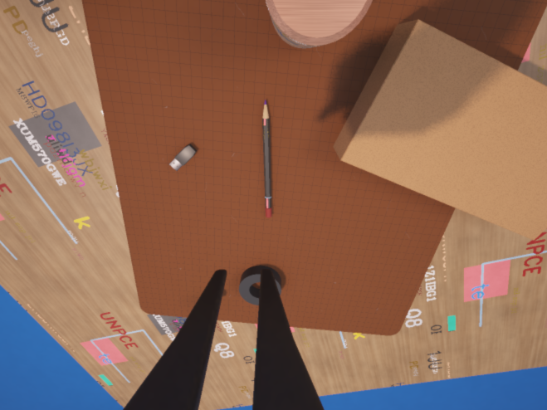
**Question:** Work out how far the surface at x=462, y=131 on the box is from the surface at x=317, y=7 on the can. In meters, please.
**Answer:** 0.19 metres

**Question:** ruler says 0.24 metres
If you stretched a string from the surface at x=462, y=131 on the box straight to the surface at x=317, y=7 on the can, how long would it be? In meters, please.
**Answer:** 0.24 metres

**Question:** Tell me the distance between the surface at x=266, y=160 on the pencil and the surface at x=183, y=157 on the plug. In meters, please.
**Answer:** 0.124 metres

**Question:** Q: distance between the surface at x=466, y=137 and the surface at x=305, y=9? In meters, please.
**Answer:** 0.255 metres

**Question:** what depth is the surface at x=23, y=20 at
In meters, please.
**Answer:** 0.347 metres

